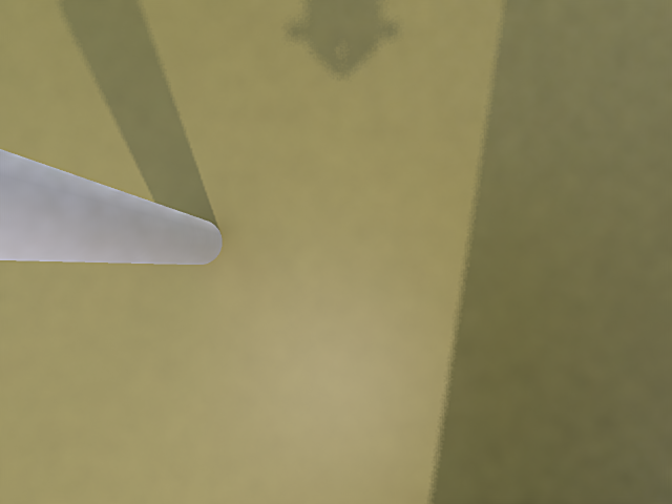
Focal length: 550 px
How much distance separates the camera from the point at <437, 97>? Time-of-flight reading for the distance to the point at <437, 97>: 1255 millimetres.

1255 millimetres

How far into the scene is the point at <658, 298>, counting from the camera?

~1235 millimetres

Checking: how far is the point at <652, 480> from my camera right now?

~1223 millimetres

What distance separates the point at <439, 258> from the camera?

~1244 millimetres

